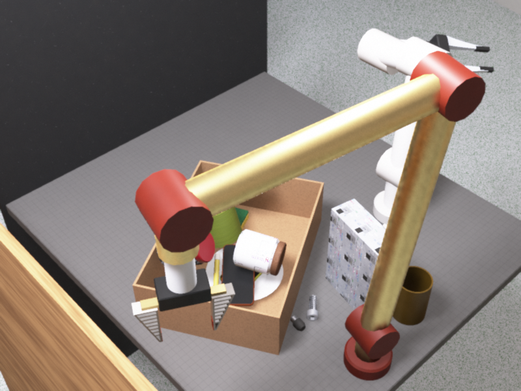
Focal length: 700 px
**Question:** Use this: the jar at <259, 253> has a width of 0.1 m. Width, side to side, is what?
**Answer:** 0.1 m

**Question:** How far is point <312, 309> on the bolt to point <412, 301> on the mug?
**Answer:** 0.2 m

